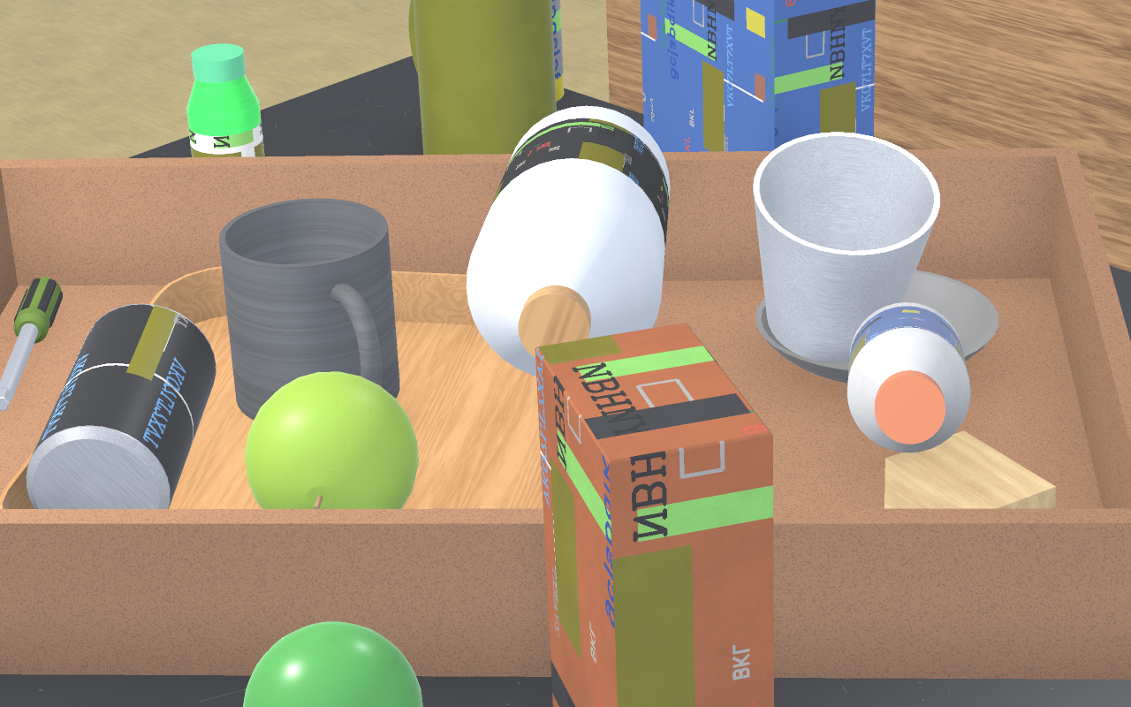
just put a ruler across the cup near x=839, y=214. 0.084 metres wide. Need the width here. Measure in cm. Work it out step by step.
True span ≈ 8.4 cm (from the question)
Answer: 8.4 cm
